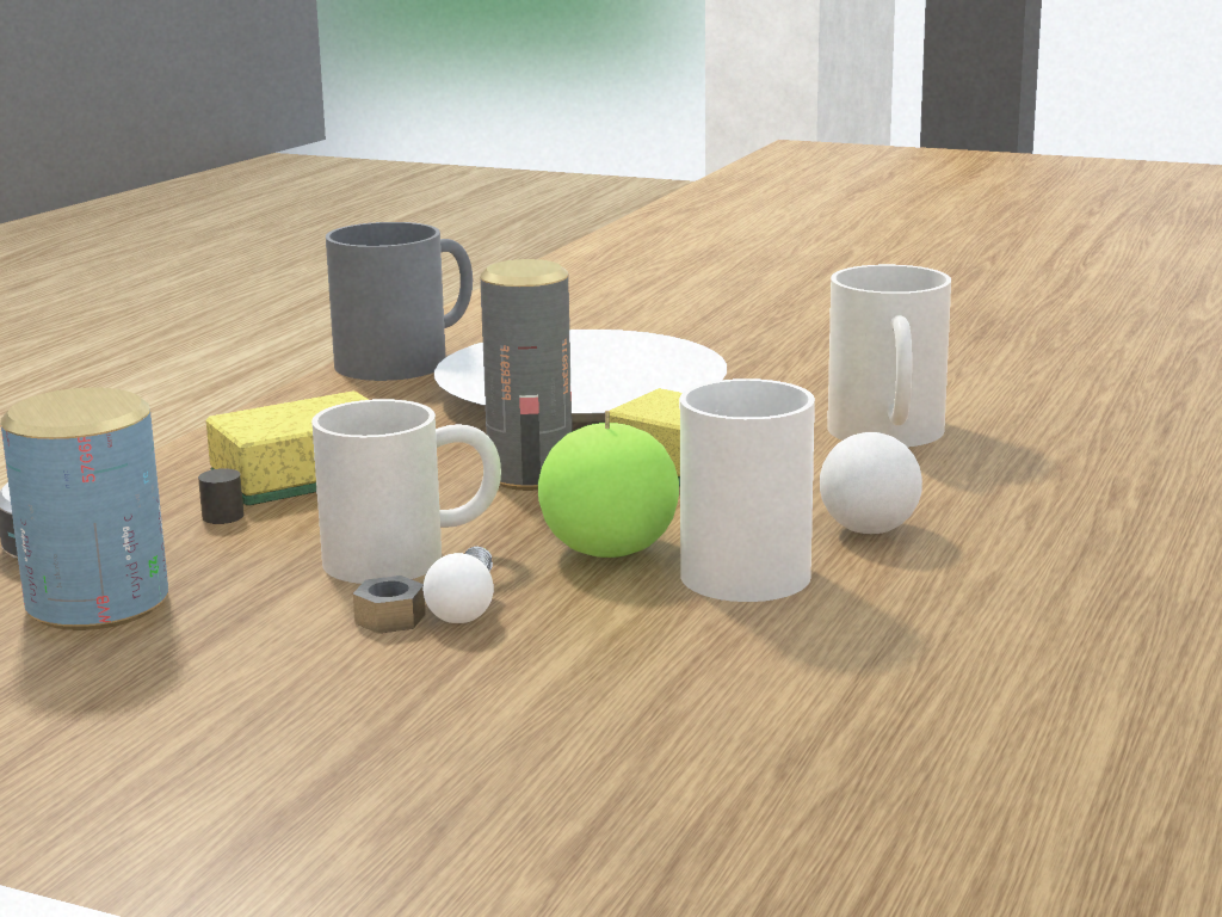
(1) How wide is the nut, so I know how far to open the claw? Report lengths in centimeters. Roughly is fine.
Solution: 4cm
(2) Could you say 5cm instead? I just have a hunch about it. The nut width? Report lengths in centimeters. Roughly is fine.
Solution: 4cm
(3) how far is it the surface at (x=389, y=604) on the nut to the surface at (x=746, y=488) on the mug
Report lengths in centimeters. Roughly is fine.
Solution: 19cm
